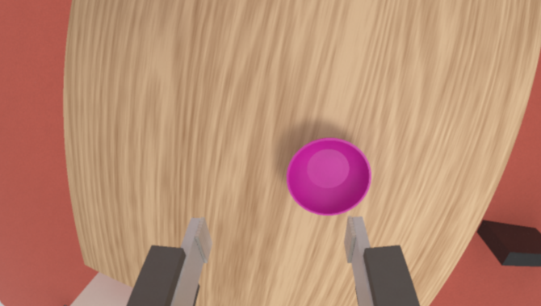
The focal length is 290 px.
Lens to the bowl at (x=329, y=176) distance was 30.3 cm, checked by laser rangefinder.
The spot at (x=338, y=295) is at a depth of 36.4 cm.
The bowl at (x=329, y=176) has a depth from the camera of 30.3 cm.
